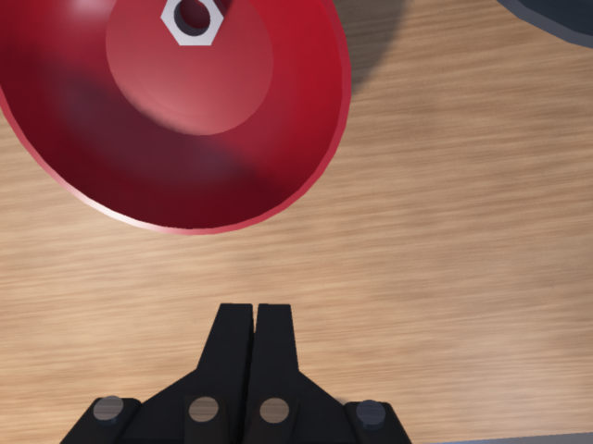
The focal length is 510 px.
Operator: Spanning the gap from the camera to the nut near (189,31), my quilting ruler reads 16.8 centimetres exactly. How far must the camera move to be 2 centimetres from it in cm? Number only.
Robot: 14.8
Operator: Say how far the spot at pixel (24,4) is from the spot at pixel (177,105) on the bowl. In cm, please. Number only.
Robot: 5.7
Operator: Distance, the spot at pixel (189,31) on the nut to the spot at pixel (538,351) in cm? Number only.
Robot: 23.1
